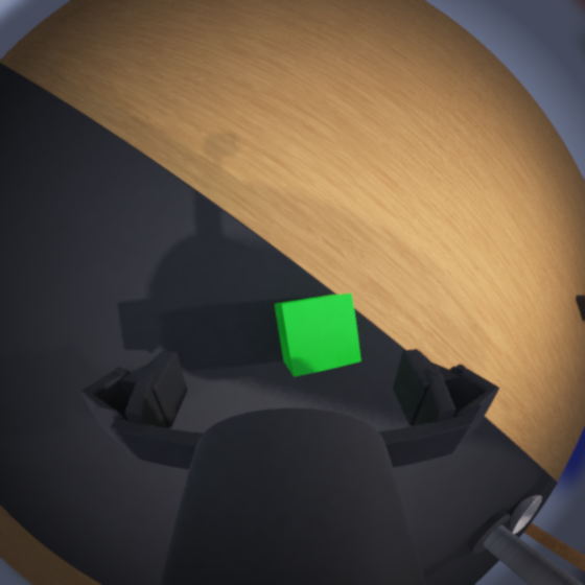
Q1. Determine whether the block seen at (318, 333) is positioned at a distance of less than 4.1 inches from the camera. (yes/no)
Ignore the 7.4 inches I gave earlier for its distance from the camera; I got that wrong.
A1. no

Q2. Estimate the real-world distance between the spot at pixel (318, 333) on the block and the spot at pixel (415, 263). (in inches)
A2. 44.5 inches

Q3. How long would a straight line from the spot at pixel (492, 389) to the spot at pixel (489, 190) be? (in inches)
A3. 71.2 inches

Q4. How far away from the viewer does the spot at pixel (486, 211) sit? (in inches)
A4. 48.3 inches

